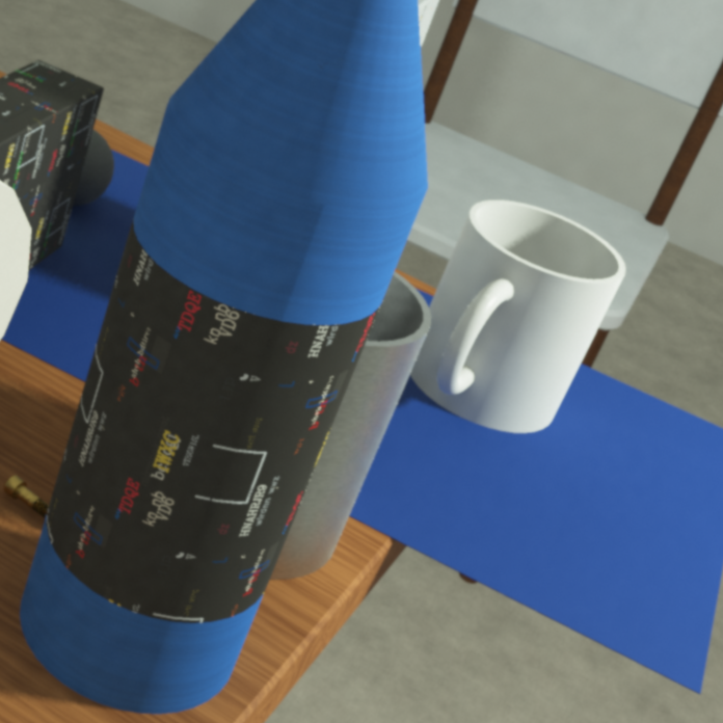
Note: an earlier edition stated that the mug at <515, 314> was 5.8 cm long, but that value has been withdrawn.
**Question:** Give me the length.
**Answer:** I'd put the mug at <515, 314> at 11.3 cm.

